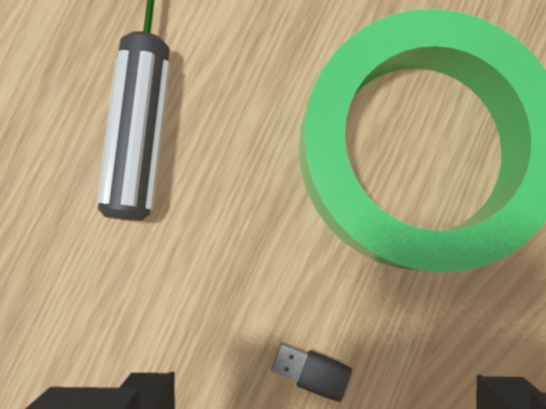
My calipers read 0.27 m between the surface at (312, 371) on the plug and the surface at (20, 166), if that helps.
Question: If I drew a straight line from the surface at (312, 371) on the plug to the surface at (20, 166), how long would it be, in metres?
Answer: 0.27

